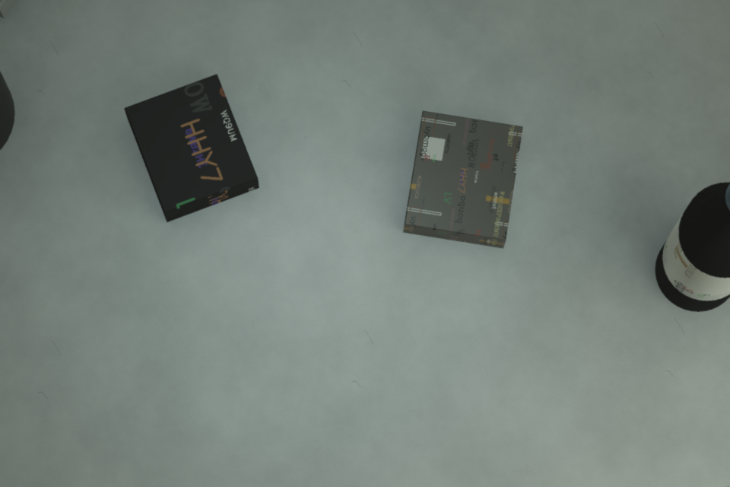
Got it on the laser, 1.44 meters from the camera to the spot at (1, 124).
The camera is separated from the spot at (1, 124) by 1.44 meters.
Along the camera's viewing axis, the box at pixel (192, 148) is 1.45 meters out.
